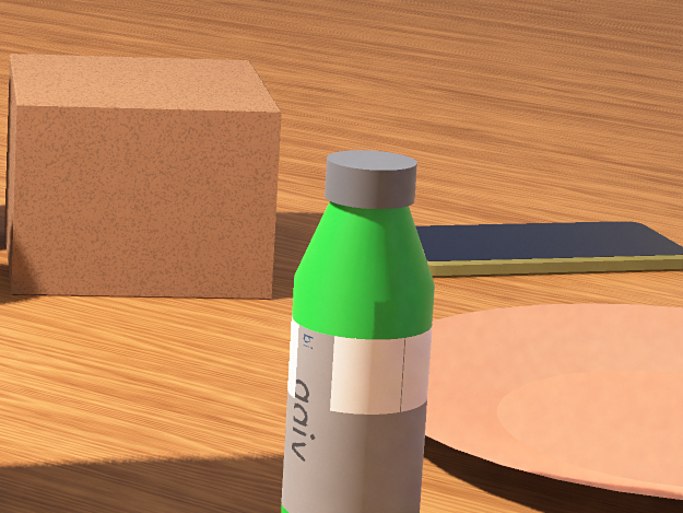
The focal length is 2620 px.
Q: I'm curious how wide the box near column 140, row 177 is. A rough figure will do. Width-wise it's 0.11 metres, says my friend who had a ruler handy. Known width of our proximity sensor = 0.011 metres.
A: The width of the box near column 140, row 177 is 0.11 metres.
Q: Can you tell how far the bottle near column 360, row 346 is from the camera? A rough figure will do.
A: Along the camera's viewing axis, the bottle near column 360, row 346 is 0.76 metres out.
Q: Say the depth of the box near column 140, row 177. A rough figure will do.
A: Measured from the camera, the box near column 140, row 177 is 1.04 metres away.
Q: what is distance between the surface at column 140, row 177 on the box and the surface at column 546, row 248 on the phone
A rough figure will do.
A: The vector from the surface at column 140, row 177 on the box to the surface at column 546, row 248 on the phone has a length of 0.2 metres.
